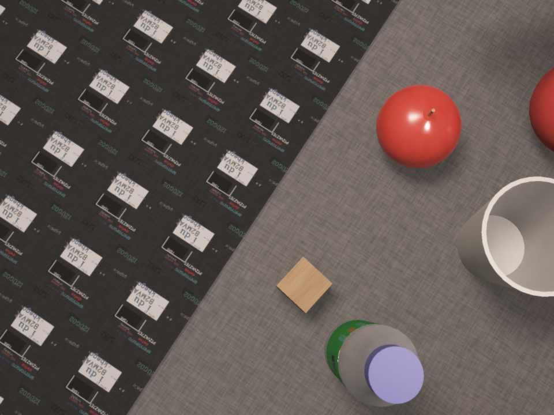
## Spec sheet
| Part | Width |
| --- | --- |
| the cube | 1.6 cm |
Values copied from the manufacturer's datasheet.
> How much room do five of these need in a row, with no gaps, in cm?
8 cm
